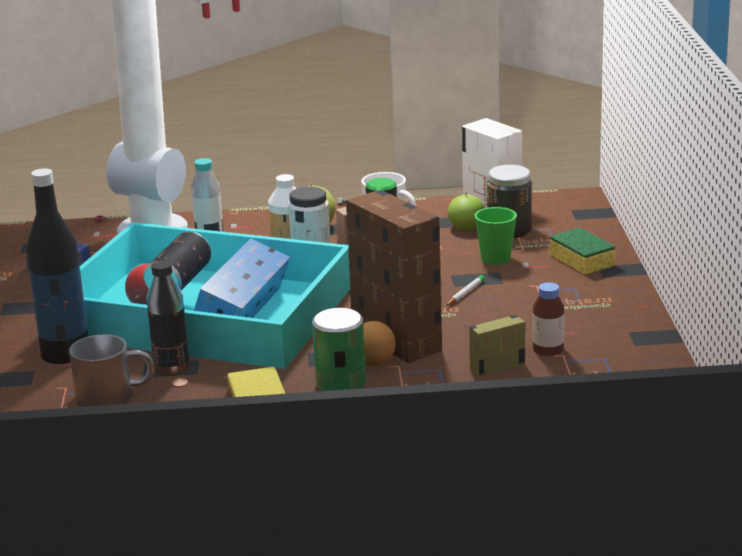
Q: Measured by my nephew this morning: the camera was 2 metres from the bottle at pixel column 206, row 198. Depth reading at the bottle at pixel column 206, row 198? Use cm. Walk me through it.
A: Distance = 200.0 cm (given)
Answer: 200.0 cm
